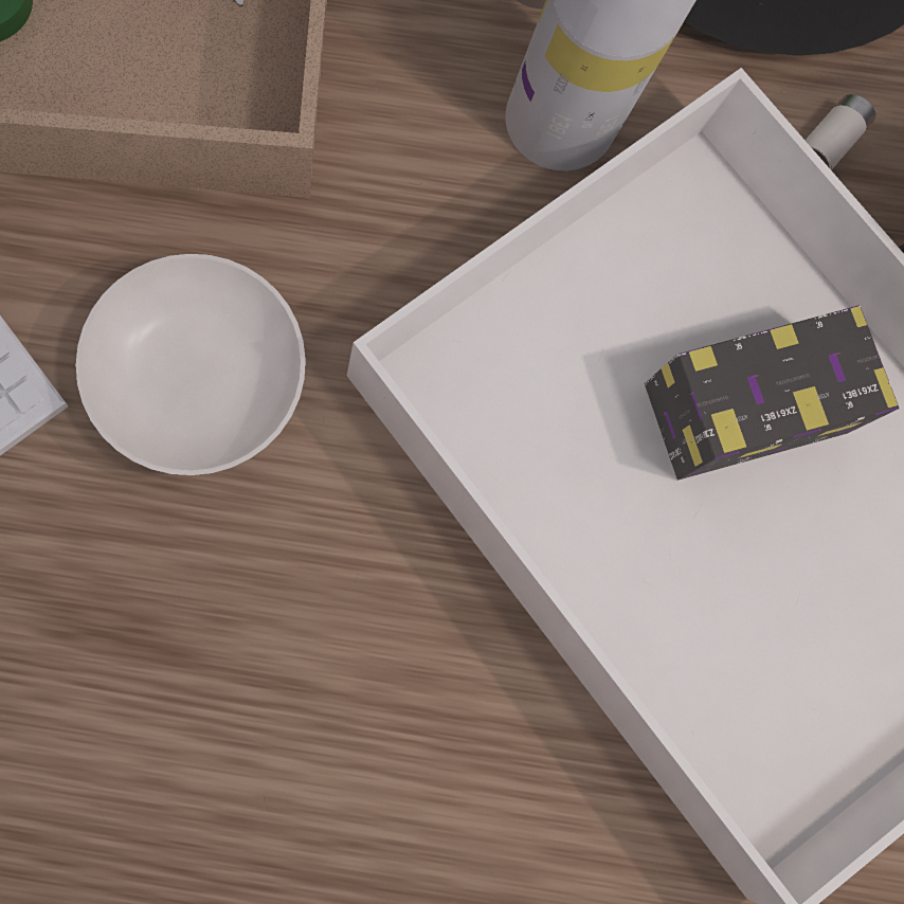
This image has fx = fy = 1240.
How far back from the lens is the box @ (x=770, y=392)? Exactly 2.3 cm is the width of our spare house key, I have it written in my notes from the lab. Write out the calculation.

True span ≈ 7.1 cm
Endpoints: (754, 333), (786, 449)
Apparent span = √((786 - 754)² + (449 - 333)²) = 120 px
Distance from the camera = focal length × true span / apparent span = 1240 × 7.1 / 120 = 73.4 cm
